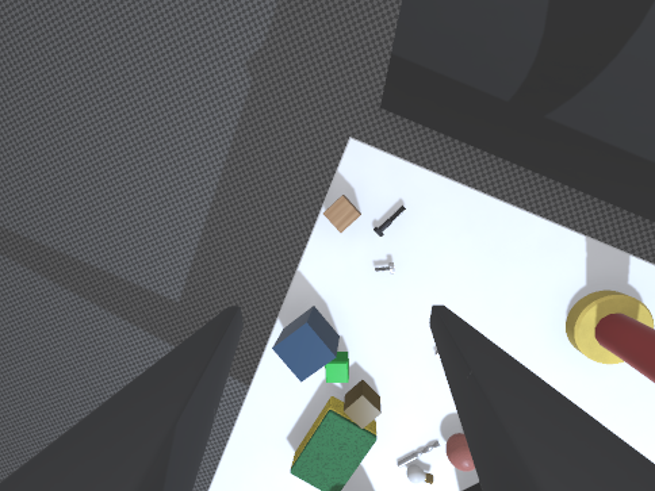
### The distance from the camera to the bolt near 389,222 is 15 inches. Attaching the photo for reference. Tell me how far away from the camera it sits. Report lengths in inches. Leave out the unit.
15

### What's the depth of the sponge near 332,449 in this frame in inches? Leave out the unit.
16.4

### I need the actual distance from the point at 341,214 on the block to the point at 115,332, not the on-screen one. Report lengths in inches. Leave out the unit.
46.9

